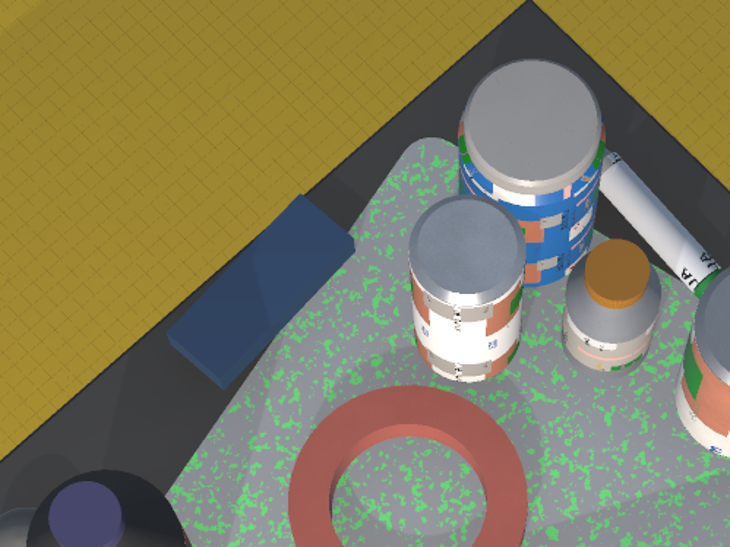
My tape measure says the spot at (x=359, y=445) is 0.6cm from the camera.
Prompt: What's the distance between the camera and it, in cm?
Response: That 0.6cm doesn't fit this picture. I'd estimate 122.4cm.

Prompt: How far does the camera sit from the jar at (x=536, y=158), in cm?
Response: 112.9cm

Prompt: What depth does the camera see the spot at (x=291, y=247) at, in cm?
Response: 125.2cm

